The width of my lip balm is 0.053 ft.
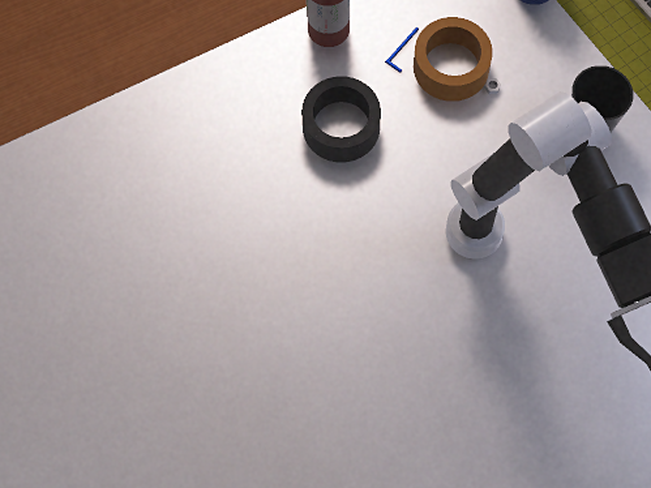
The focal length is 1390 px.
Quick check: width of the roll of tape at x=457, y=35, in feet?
0.3 ft

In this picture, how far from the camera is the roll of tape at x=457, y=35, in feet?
6.3 ft

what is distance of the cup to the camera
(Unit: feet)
6.1 ft

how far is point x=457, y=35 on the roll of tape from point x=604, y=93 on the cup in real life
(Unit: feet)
0.7 ft

